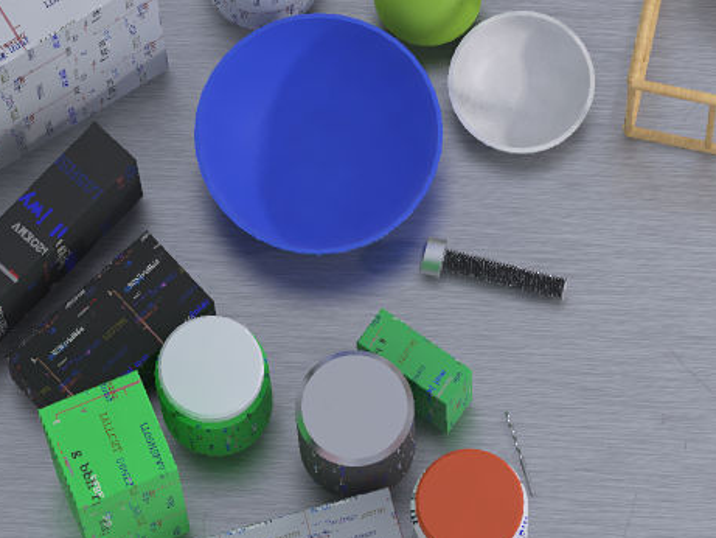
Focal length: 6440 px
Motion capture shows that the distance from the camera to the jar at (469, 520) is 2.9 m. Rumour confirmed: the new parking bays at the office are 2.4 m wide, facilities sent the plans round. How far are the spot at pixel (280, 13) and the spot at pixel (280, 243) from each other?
~0.1 m
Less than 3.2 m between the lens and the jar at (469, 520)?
yep
